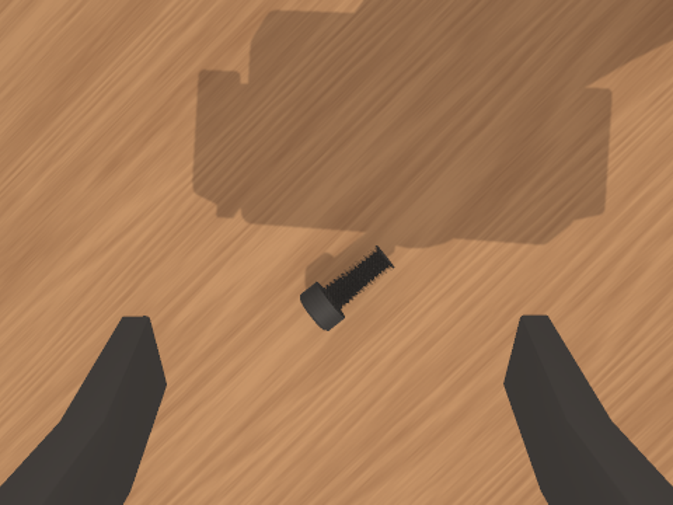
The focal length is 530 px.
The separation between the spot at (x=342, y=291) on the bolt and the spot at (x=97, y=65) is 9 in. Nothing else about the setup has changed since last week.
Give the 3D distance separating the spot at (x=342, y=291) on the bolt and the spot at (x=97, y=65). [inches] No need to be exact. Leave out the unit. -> 9
